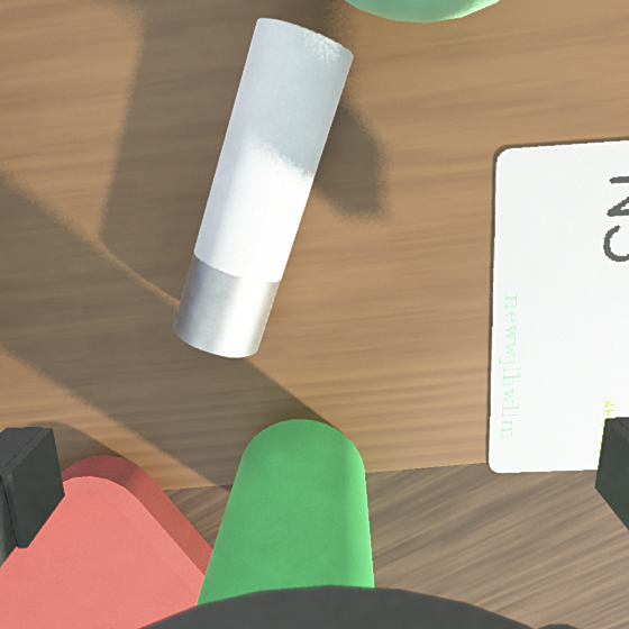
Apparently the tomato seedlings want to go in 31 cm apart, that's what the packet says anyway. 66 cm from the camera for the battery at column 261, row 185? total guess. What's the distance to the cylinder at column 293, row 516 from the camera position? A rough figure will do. 11 cm
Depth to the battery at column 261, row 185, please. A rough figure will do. 11 cm
